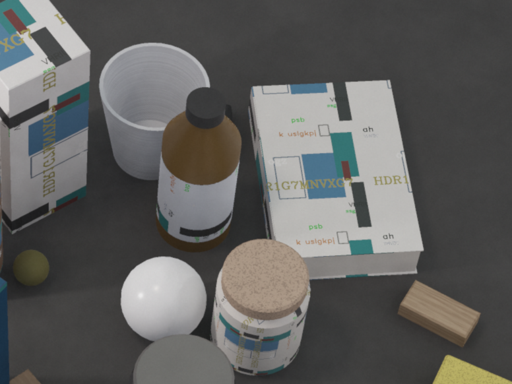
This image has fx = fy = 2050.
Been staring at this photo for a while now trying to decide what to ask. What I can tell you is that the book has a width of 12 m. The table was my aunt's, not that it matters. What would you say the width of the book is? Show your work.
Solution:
12 m can't be right, so I'll go by the picture.
Depth ~ 167.5 cm
Opposite edges: (260, 191), (407, 169)
Span in the image = sqrt((407 - 260)**2 + (191 - 169)**2) = 149 px
Real span = depth * span in the image / focal length = 167.5 * 149 / 2050 = 12.2 cm
